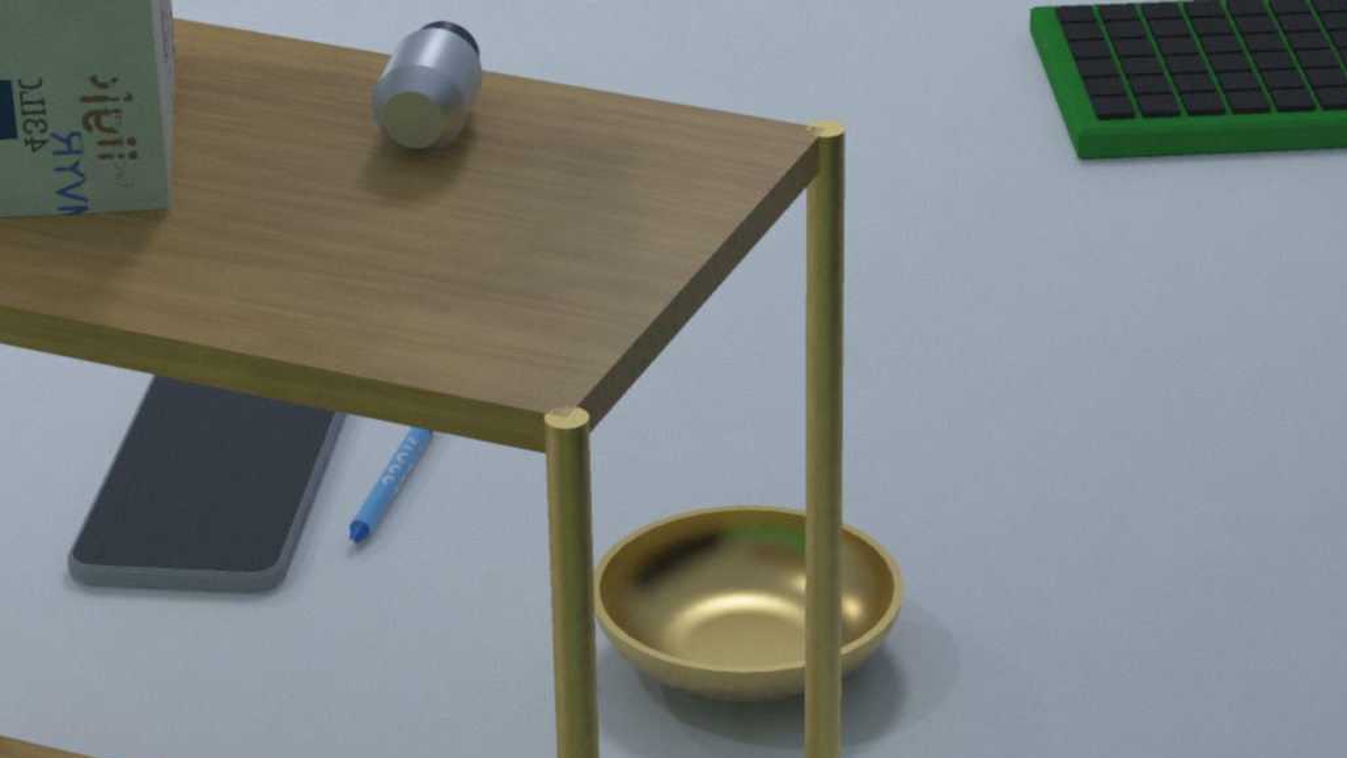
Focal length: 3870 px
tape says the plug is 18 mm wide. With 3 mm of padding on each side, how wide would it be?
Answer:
24 mm
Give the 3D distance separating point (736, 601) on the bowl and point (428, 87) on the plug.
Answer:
276 mm
